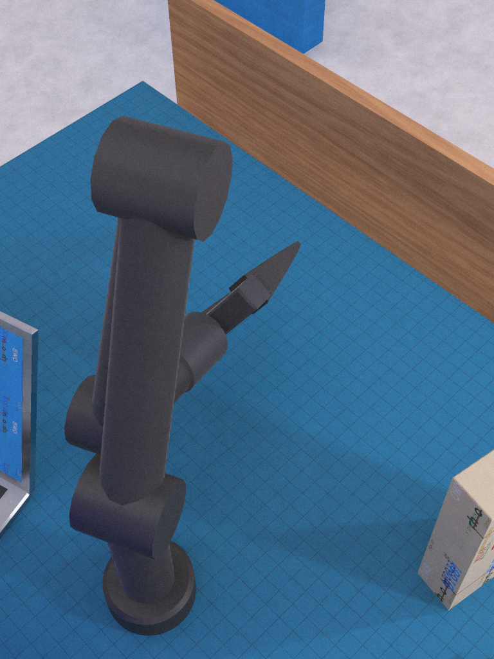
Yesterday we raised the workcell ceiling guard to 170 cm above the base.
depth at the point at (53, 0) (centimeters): 266.8
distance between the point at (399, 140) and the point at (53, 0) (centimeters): 197.8
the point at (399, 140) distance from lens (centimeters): 99.6
